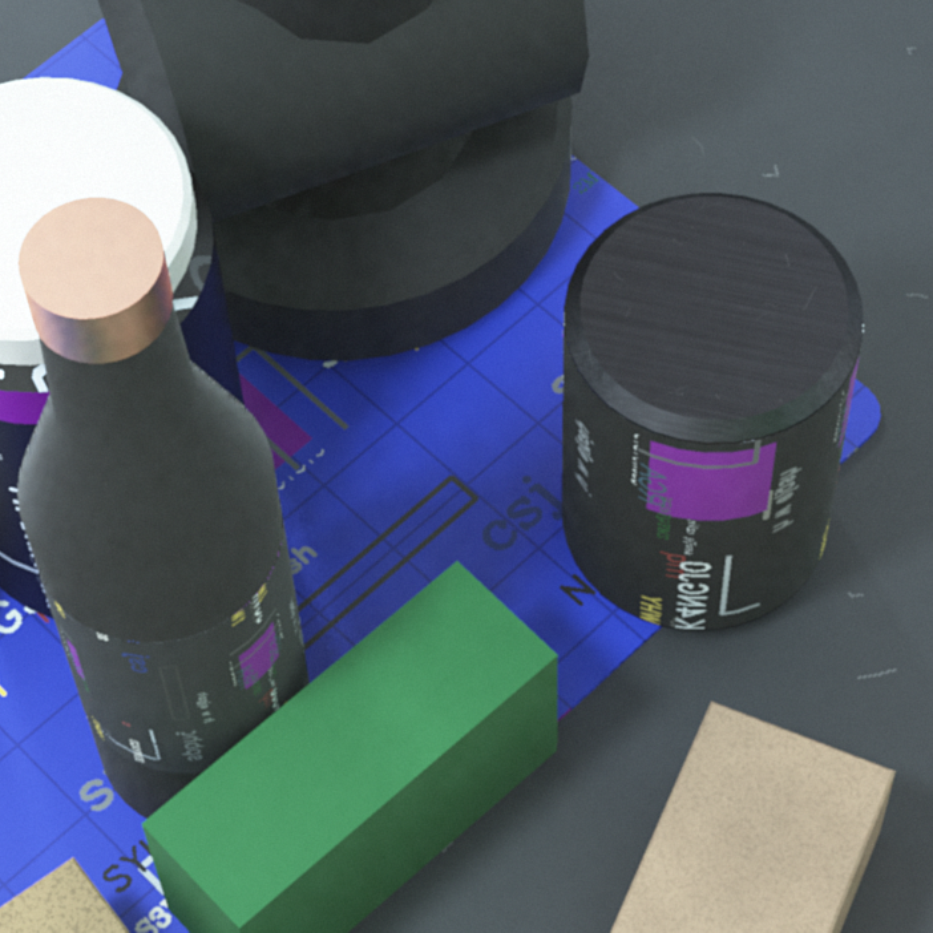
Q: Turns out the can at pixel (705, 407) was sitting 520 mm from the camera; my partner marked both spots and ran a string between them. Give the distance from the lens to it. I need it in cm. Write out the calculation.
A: Distance ≈ 52.0 cm (from the question)
Answer: 52.0 cm
